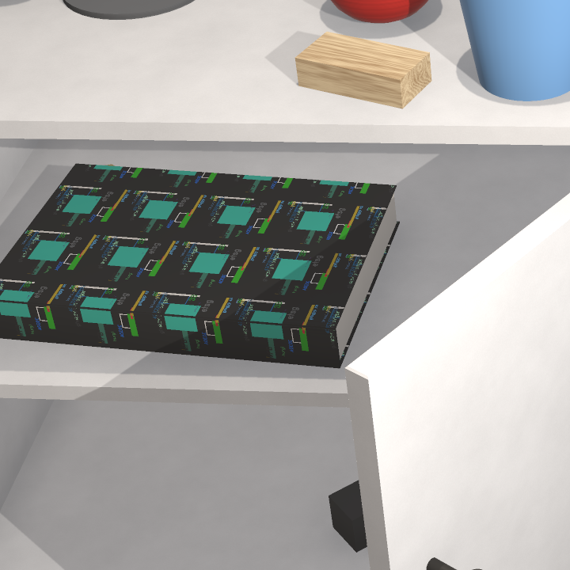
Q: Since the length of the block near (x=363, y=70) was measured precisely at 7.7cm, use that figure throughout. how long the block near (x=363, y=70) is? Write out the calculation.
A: Real size ≈ 7.7 cm, as given
Answer: 7.7 cm
